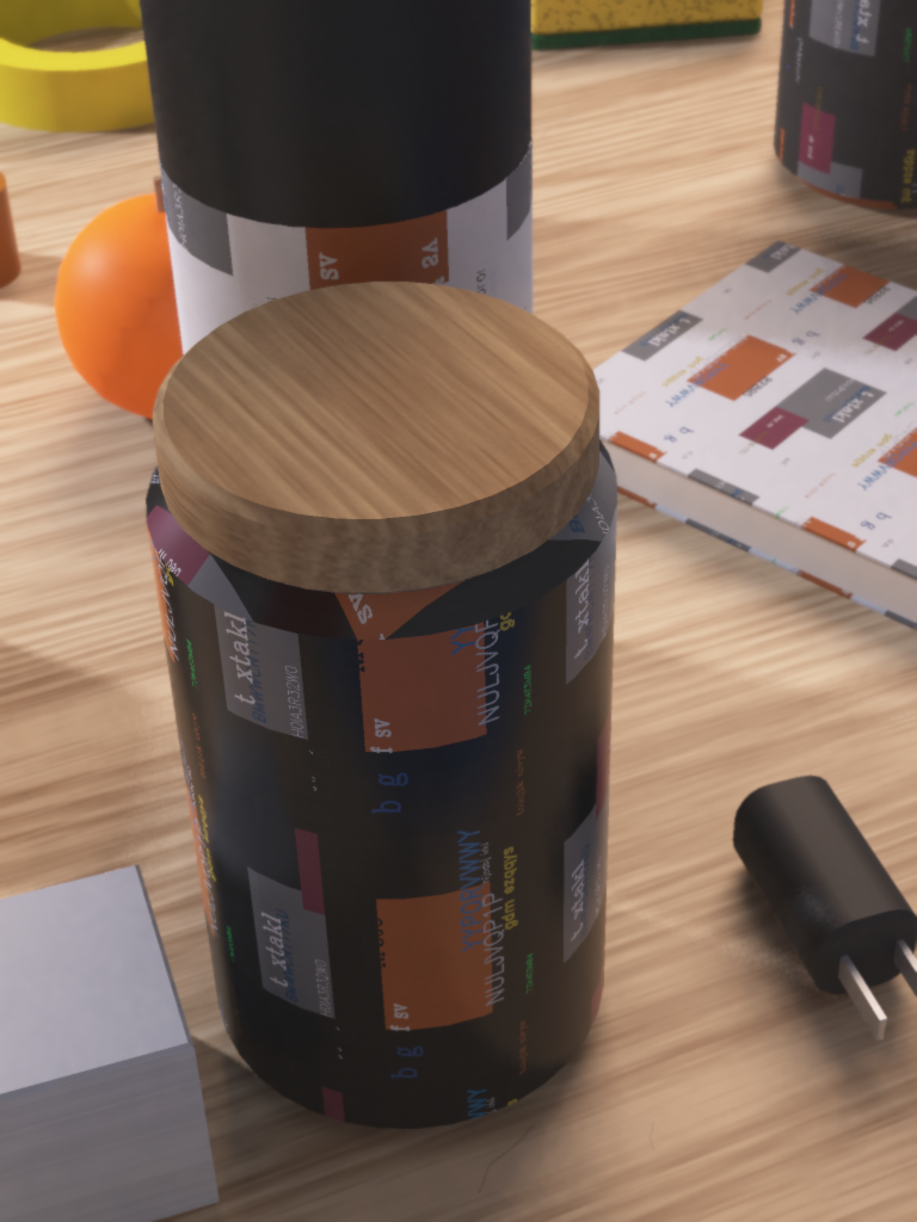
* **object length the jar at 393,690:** 164 mm
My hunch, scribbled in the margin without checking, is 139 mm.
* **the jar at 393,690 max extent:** 164 mm
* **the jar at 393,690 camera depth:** 343 mm
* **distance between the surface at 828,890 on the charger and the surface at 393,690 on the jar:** 138 mm
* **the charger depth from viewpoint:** 440 mm
